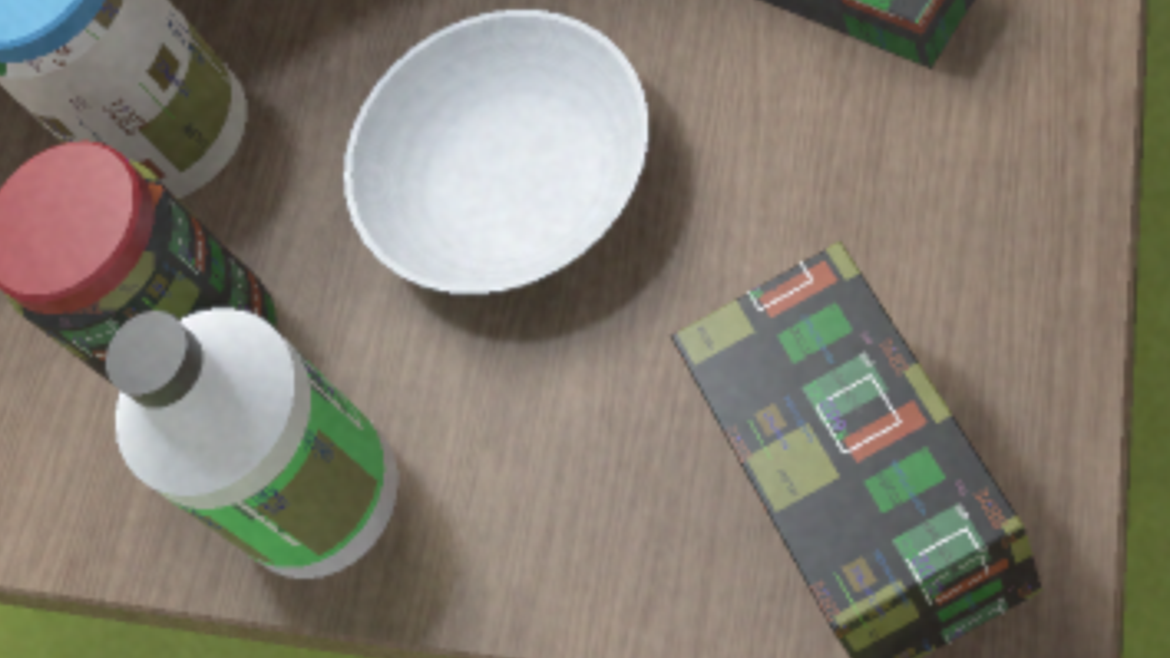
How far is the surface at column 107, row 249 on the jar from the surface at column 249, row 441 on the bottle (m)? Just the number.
0.093
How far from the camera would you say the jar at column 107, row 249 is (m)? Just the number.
0.683
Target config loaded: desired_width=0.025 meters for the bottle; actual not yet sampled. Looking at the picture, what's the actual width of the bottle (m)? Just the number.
0.066
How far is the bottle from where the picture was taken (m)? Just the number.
0.643
